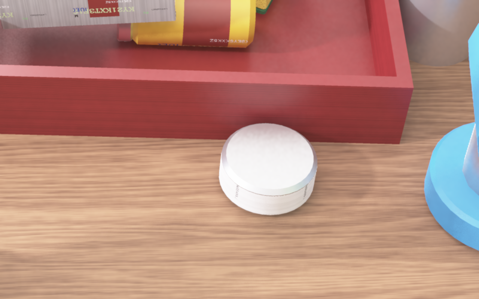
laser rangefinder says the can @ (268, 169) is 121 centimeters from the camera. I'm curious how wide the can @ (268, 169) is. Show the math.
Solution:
Depth ≈ 121.0 cm (your figure)
Edges: (220, 160), (314, 178)
Span in pixels = √((314 − 220)² + (178 − 160)²) = 96 px
Focal length ≈ 1380 px
Real span = depth × span in pixels / focal length = 121.0 × 96 / 1380 = 8.4 cm
